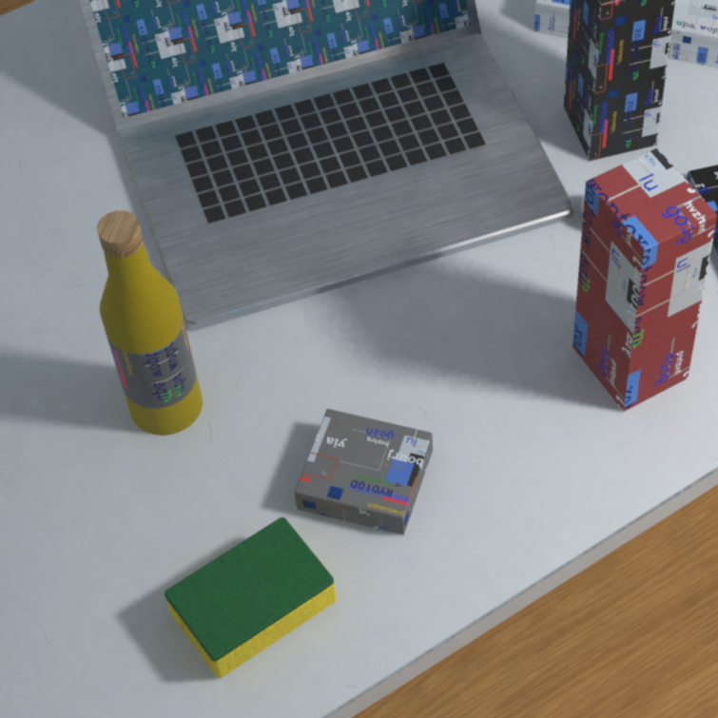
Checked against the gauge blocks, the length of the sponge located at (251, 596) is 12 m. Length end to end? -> Roughly 0.11 m. The 12 m figure must have the wrong number or unit.
